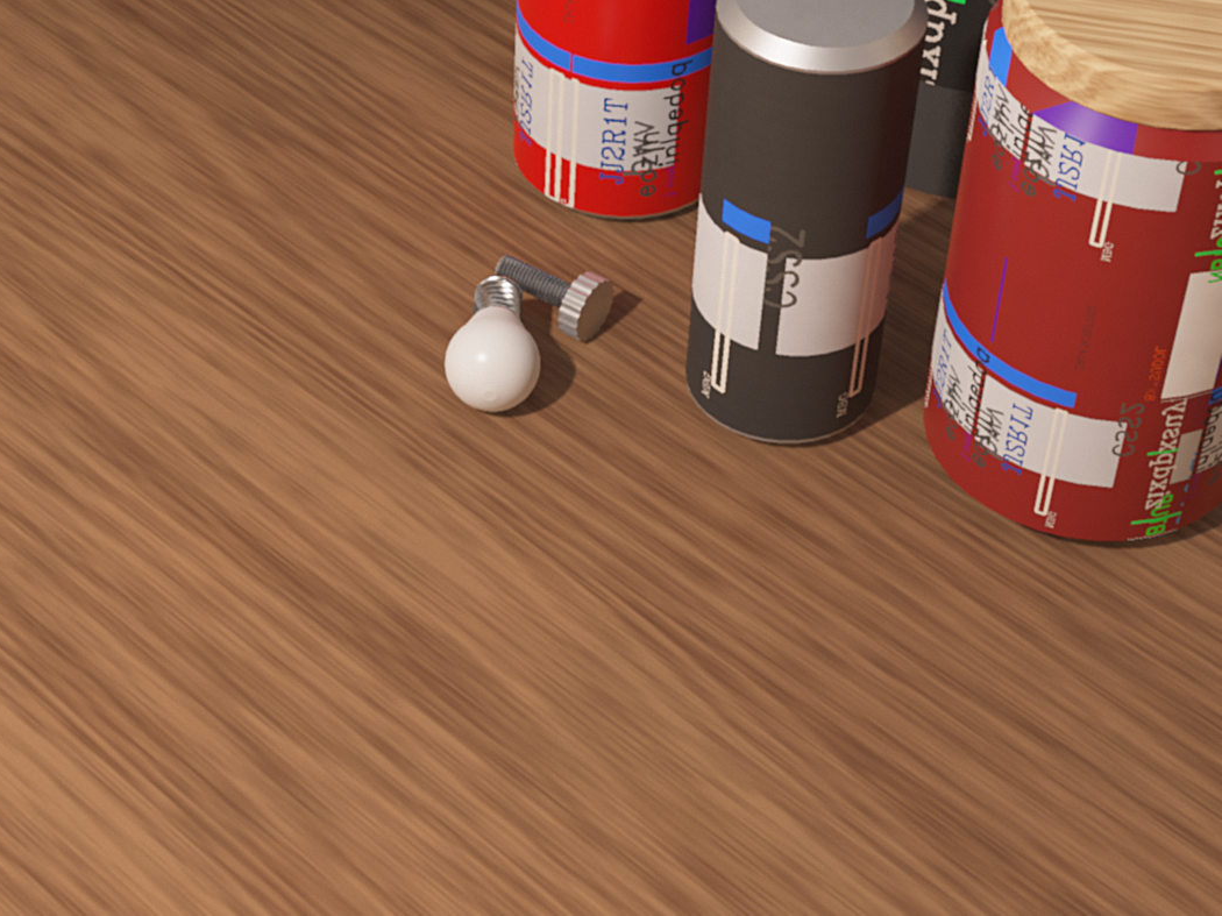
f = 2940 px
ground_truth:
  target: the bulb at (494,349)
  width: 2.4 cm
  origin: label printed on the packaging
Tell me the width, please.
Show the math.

Real span: about 2.4 cm (from the question)
No estimate is needed, so the answer is 2.4 cm.
